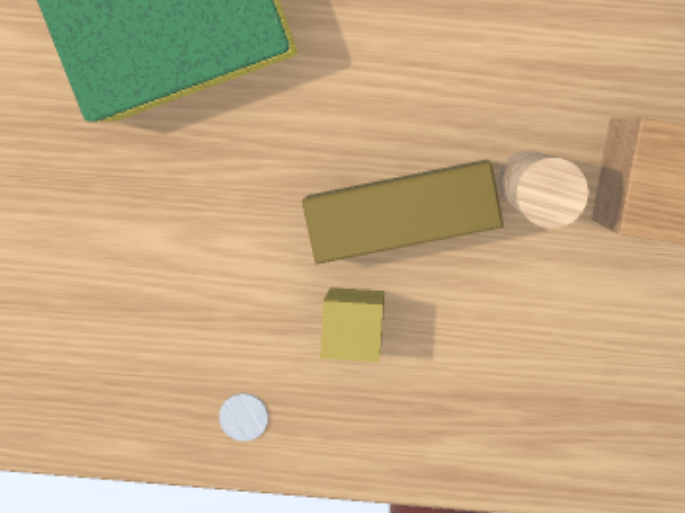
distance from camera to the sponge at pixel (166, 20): 0.336 m
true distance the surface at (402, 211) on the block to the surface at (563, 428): 0.146 m
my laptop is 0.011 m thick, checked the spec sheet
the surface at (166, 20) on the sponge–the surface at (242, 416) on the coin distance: 0.201 m
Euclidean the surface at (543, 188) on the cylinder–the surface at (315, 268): 0.131 m
